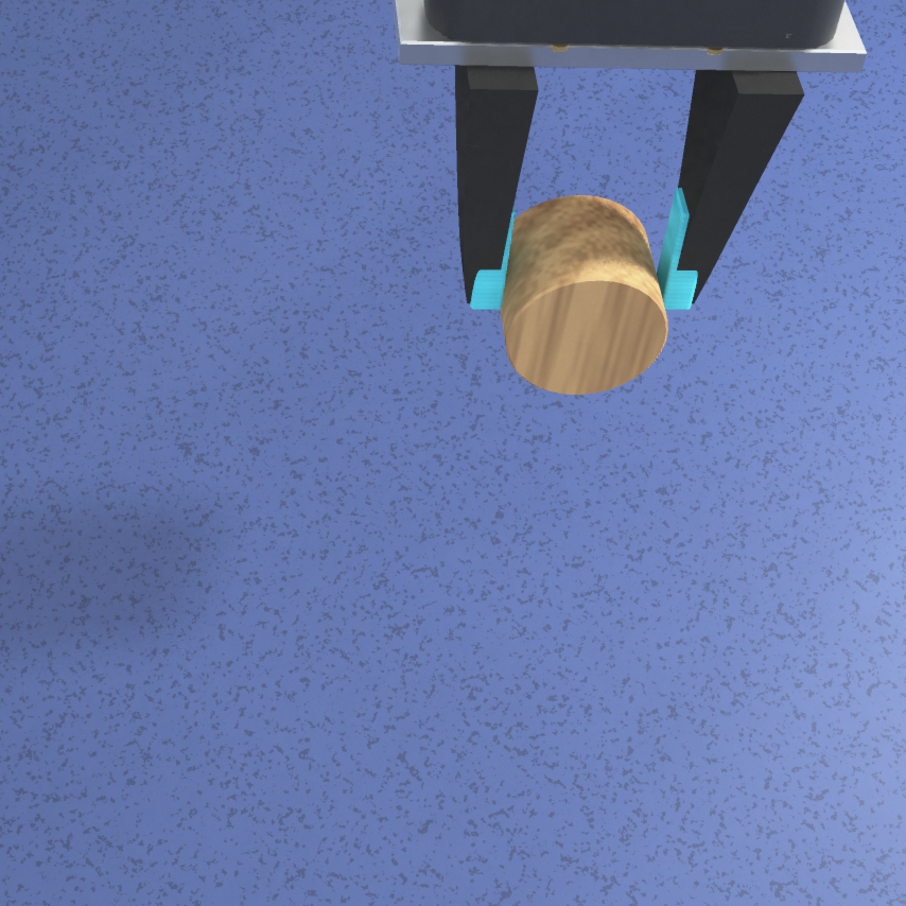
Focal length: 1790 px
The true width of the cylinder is 3.9 cm.
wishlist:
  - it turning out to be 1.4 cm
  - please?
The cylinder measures 3.9 cm across.
